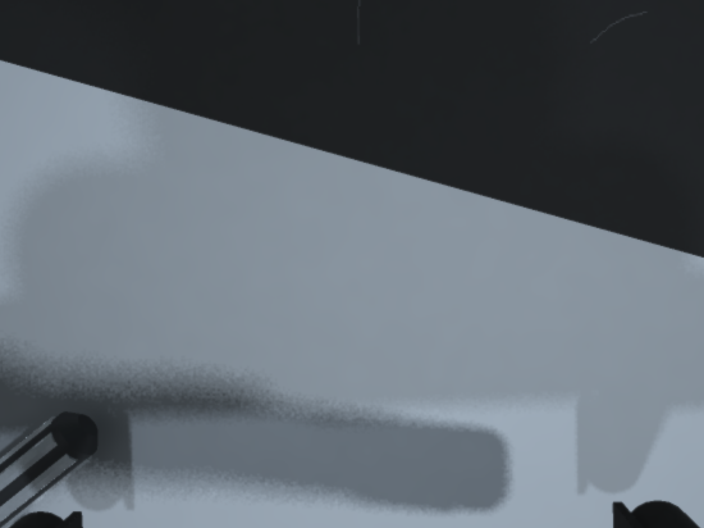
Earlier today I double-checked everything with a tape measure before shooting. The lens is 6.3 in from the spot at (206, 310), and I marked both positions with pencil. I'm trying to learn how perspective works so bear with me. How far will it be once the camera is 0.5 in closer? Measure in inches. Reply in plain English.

That would be 5.8 in.

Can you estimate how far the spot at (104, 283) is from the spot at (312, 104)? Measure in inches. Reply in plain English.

2.5 in

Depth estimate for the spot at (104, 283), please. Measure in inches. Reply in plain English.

The depth is 6.3 in.

